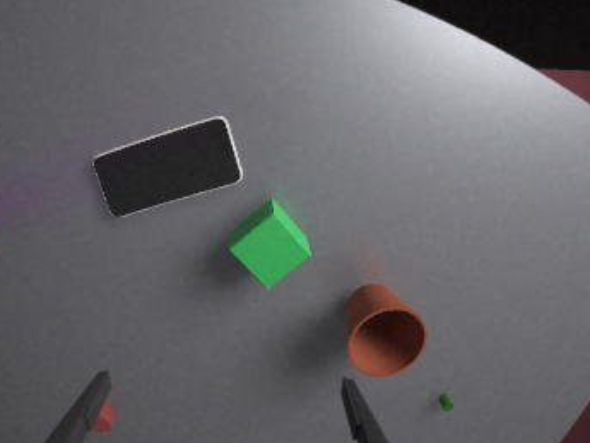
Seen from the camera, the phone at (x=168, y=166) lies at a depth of 0.412 m.
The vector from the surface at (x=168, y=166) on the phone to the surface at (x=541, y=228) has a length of 0.435 m.
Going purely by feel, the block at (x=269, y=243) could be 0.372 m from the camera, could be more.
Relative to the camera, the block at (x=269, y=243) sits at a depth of 0.396 m.
